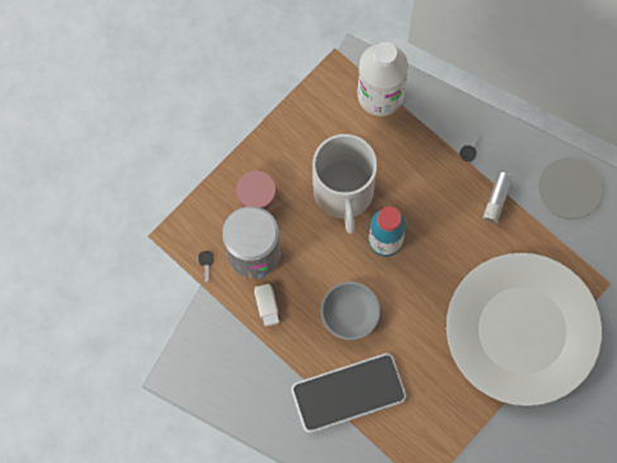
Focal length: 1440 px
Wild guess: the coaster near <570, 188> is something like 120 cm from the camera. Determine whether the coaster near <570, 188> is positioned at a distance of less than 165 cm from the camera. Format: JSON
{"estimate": false}
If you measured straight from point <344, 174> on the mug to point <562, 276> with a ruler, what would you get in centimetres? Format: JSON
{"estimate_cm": 33}
